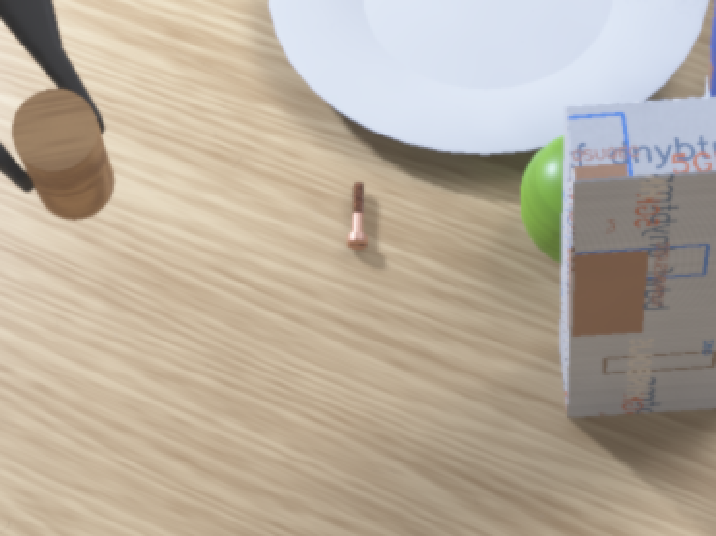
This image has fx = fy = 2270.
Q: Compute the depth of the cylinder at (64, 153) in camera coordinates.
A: around 78.6 cm
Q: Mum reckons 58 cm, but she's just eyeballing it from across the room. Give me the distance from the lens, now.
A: around 78.6 cm
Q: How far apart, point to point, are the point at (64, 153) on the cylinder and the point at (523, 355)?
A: around 28.6 cm
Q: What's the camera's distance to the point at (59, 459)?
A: around 98.6 cm
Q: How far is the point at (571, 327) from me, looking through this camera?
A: around 91.7 cm
